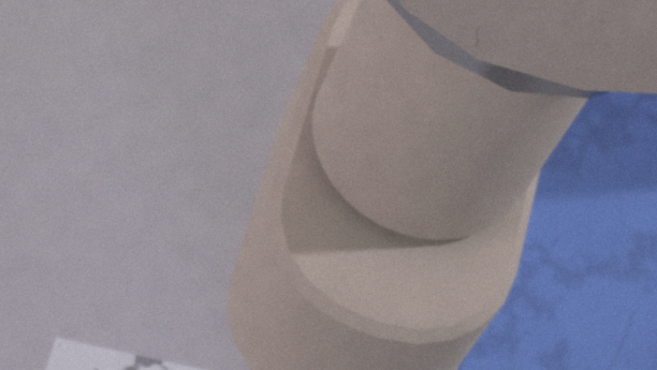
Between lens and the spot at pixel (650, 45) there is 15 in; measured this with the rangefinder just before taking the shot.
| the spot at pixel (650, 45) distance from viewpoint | 15 in |
